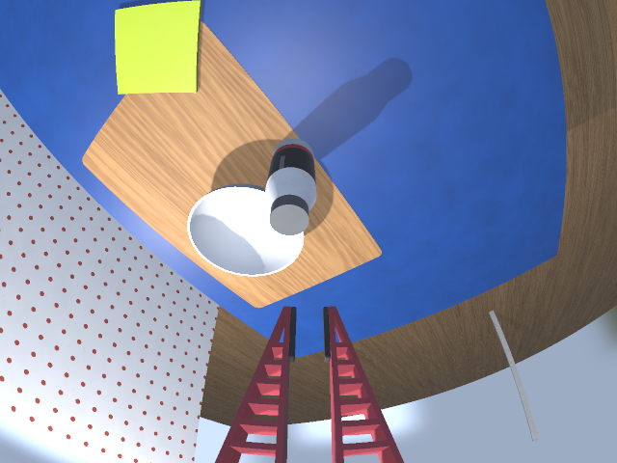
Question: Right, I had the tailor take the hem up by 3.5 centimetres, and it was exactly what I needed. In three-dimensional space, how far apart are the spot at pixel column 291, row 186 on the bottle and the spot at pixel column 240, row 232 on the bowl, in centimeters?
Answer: 16.2

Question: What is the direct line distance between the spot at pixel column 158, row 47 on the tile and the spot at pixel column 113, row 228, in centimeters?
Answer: 63.1

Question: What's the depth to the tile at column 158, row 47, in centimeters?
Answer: 20.5

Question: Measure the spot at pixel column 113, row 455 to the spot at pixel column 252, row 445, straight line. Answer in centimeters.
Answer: 65.1

